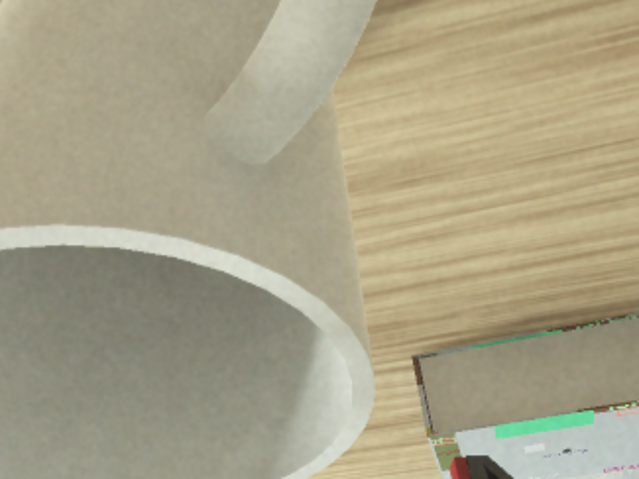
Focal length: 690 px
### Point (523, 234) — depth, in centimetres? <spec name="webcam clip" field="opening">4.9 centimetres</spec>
approx. 23.7 centimetres

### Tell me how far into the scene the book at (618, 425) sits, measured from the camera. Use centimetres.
approx. 26.4 centimetres

